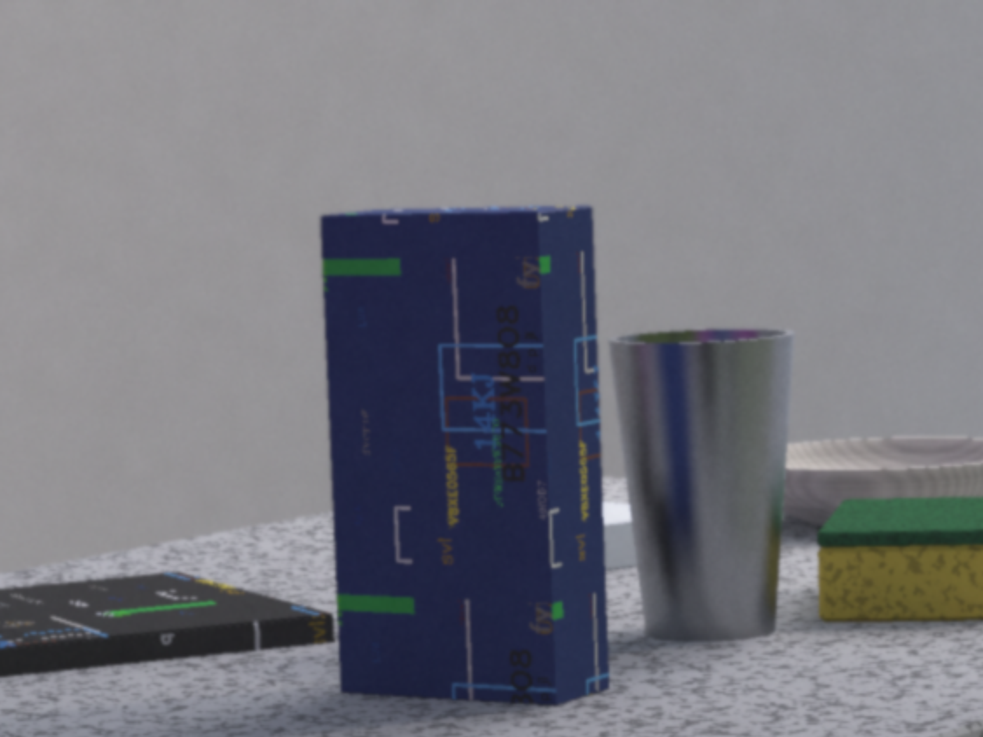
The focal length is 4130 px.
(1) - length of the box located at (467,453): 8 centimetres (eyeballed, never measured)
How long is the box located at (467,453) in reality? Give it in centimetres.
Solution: 17 centimetres.
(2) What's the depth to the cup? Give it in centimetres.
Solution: 155 centimetres.
